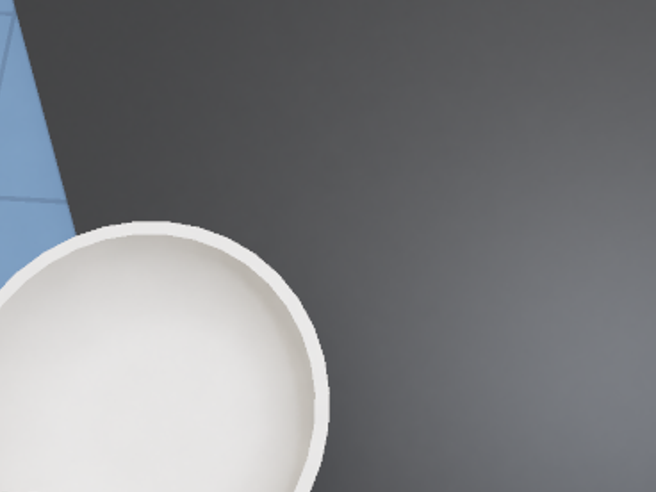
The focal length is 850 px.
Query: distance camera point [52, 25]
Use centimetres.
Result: 24.6 centimetres
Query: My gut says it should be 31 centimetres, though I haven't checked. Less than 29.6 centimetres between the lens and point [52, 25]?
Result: Yes
